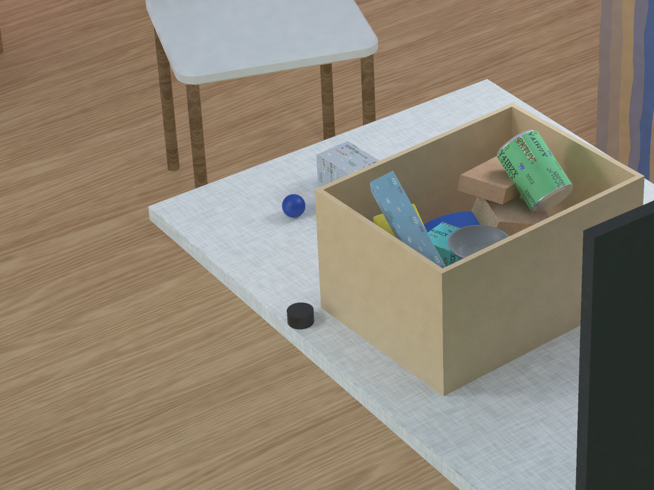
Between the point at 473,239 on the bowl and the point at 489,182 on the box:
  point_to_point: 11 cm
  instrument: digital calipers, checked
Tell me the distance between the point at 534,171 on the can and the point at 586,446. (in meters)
~0.82 meters.

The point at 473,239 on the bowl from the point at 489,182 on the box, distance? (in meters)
0.11 meters.

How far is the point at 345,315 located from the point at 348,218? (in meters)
~0.23 meters.

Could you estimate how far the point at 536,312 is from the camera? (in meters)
~3.85 meters.

